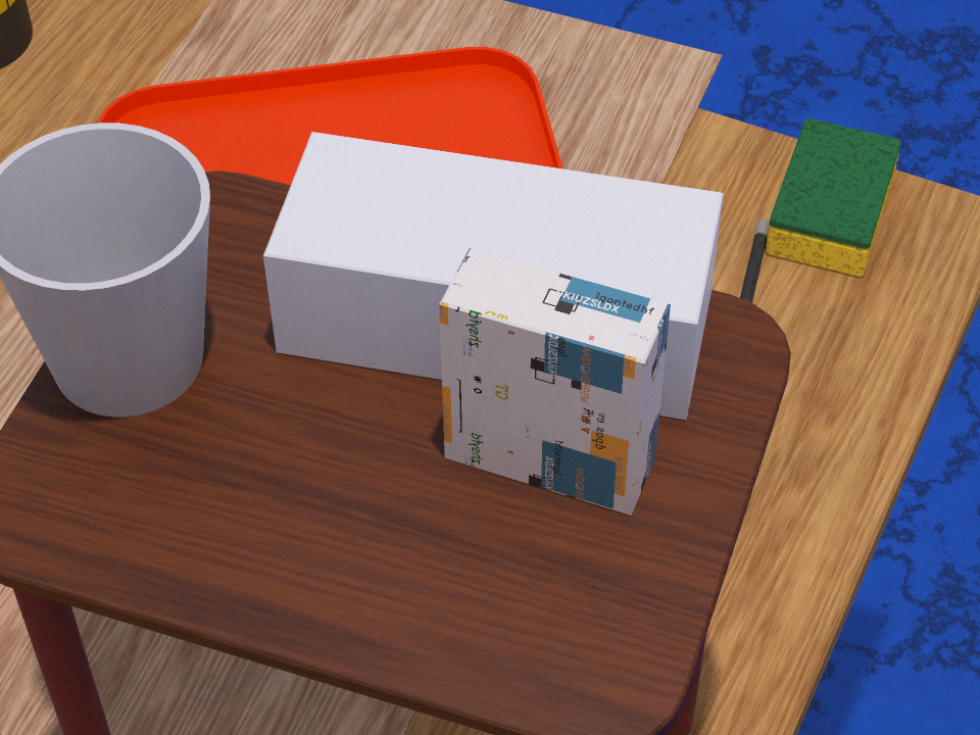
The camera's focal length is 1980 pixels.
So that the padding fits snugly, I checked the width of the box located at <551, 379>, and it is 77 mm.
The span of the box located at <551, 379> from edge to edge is 77 mm.
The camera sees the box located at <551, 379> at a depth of 646 mm.
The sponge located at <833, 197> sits 1150 mm from the camera.
